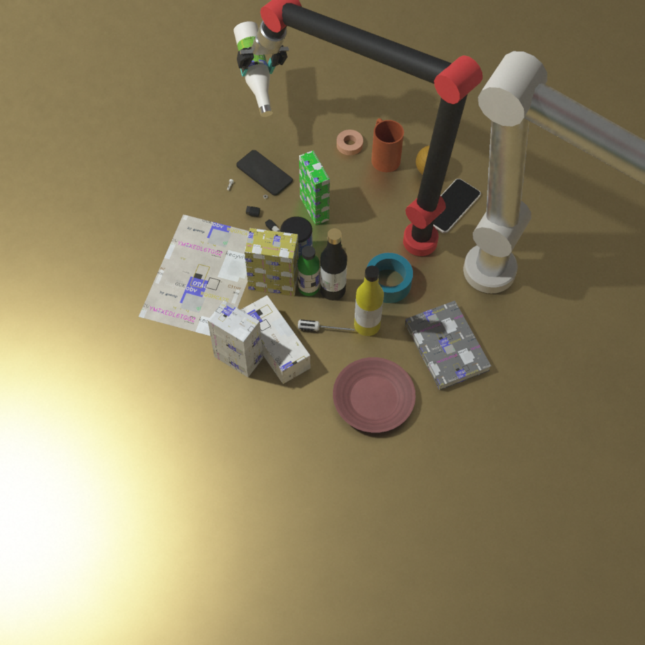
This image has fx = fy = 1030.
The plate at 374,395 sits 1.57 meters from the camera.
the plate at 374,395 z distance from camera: 1.57 meters
